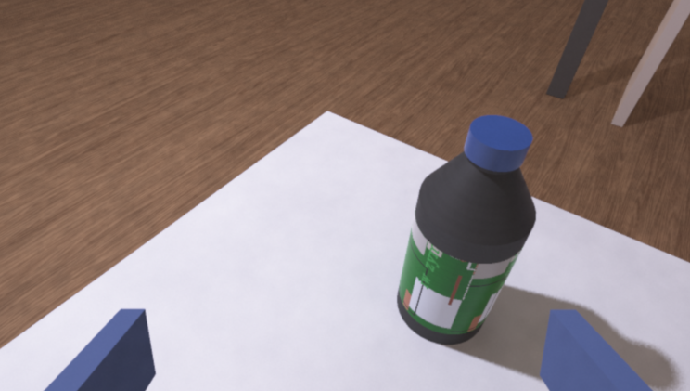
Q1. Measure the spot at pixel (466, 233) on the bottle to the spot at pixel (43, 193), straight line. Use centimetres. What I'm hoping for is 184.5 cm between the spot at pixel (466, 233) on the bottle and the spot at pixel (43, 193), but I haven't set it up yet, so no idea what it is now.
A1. 145.6

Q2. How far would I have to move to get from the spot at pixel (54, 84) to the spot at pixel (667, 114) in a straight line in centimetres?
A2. 254.5

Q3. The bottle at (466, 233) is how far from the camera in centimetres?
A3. 21.6

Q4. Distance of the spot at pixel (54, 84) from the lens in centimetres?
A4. 174

